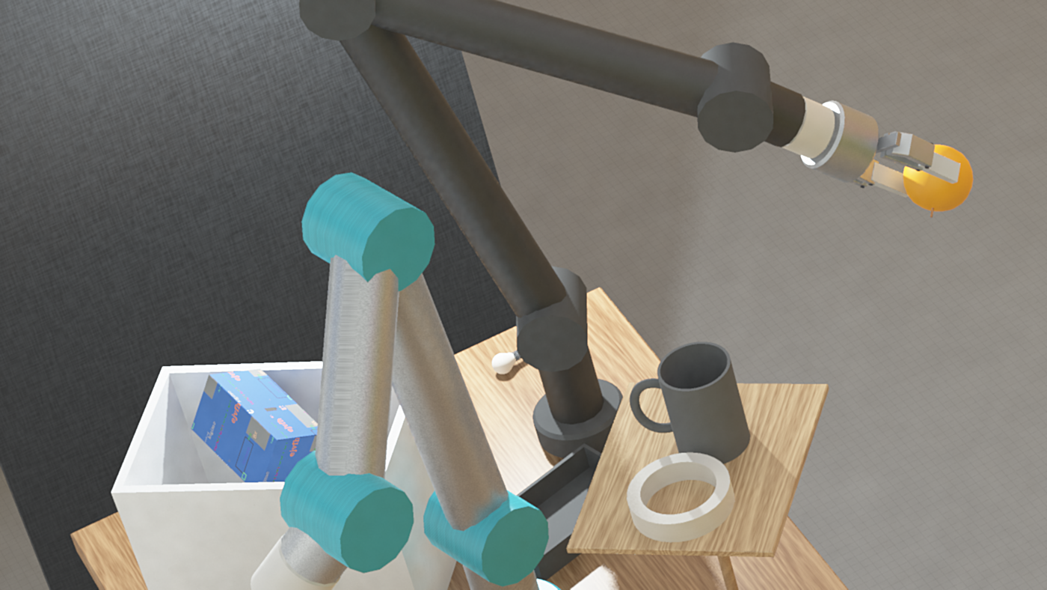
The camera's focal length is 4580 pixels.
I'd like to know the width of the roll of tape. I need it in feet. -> roughly 0.3 feet
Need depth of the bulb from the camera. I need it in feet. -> roughly 16.9 feet
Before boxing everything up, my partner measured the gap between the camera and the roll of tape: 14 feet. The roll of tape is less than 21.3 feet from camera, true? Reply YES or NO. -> YES
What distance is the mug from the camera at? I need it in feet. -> roughly 14.1 feet
